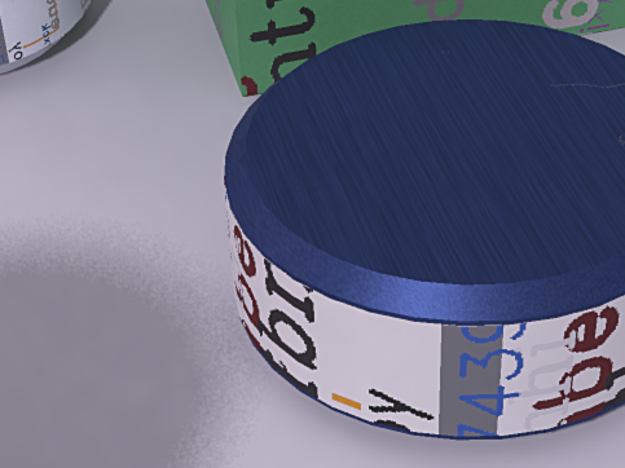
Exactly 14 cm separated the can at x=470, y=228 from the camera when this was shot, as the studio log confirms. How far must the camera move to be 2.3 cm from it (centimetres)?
That would be 11.7 cm.
